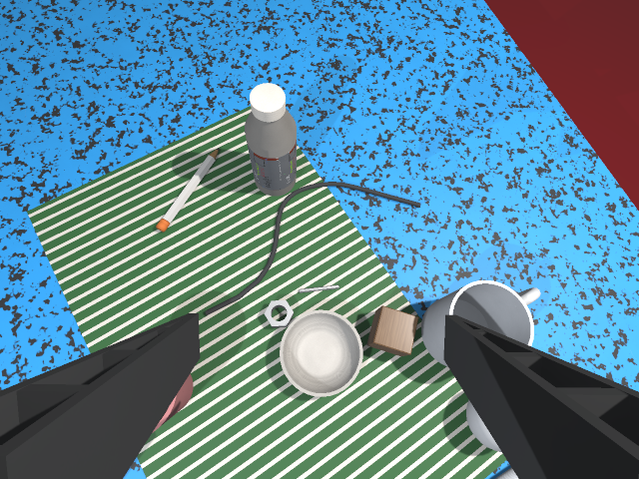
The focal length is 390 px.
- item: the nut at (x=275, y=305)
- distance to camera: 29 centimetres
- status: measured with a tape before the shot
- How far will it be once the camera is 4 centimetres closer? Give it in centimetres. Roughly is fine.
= 25
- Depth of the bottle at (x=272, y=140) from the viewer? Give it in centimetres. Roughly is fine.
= 26
